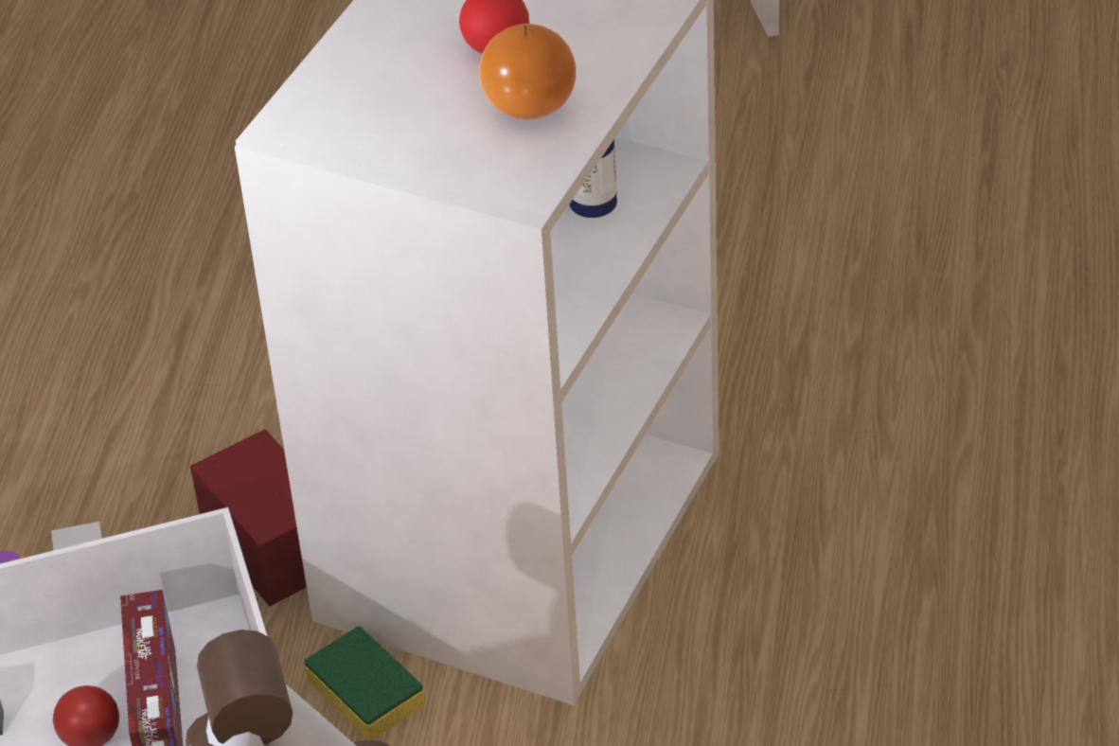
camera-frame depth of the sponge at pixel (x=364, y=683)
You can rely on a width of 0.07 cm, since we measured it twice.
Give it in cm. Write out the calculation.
0.07 cm can't be right, so I'll go by the picture.
Real span ≈ 7.3 cm
Opposite edges: (337, 710), (390, 655)
Span in pixels = √((390 - 337)² + (710 - 655)²) = 76 px
Focal length ≈ 2830 px
Distance from the camera = focal length · real span / span in pixels = 2830 · 7.3 / 76 = 271.8 cm
